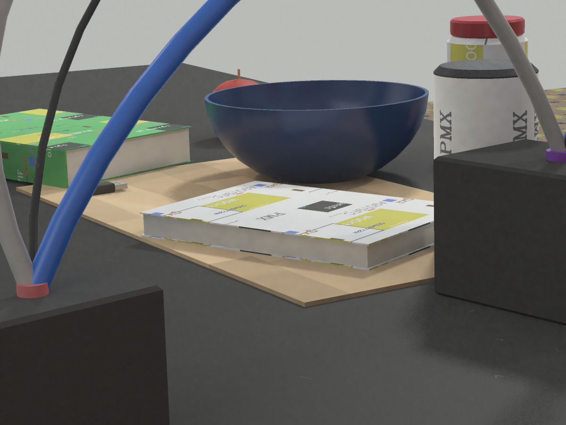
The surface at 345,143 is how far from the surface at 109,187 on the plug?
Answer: 194 mm.
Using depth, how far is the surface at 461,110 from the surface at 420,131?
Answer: 556 mm.
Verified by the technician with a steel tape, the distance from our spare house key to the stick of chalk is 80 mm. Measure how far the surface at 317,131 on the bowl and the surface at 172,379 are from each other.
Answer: 445 mm.
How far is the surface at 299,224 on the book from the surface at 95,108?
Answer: 761 mm.
